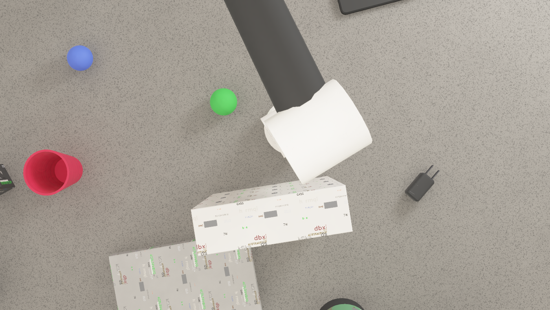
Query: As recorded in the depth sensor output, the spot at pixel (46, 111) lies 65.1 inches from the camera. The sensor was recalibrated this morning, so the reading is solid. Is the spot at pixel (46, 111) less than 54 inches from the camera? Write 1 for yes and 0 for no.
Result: 0
